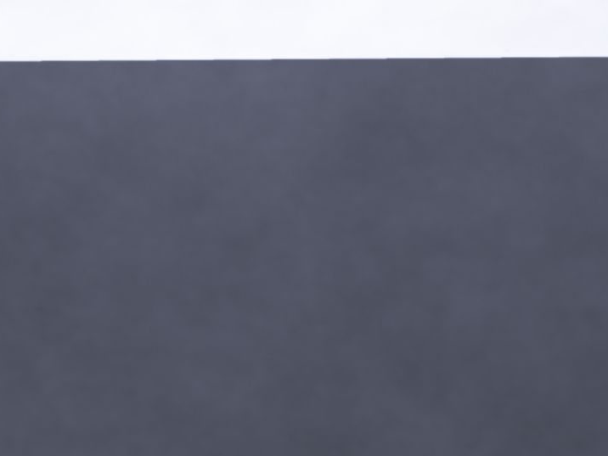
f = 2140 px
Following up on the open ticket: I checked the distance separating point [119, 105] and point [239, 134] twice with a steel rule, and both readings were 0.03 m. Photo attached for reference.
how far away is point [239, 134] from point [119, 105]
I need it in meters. 0.03m.
